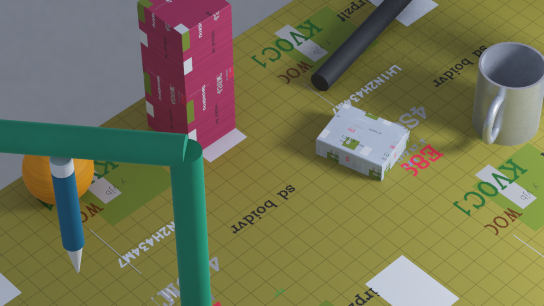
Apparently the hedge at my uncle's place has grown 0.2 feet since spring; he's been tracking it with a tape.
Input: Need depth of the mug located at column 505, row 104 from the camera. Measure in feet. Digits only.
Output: 5.8
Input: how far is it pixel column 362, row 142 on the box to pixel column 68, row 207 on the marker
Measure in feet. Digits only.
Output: 2
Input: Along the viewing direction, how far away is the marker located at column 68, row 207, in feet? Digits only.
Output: 4
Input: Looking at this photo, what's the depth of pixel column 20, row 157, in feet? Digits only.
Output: 9
